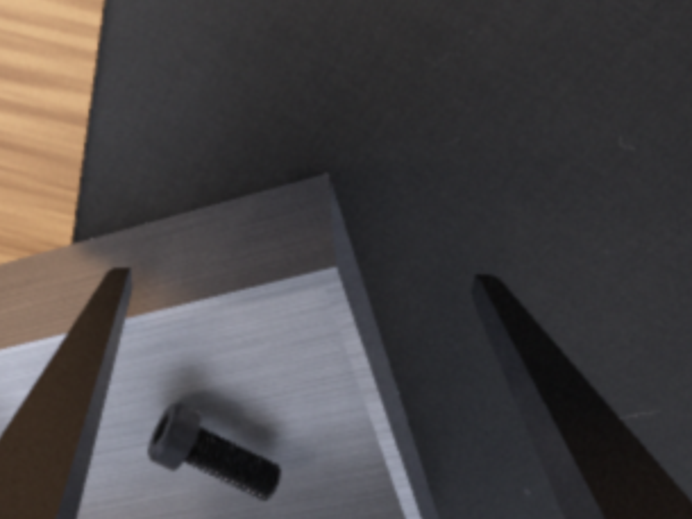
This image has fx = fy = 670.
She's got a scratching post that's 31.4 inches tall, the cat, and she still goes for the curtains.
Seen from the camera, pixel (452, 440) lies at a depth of 7.5 inches.
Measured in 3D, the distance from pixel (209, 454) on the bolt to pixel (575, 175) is 4.2 inches.
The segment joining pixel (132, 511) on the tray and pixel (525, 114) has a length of 6 inches.
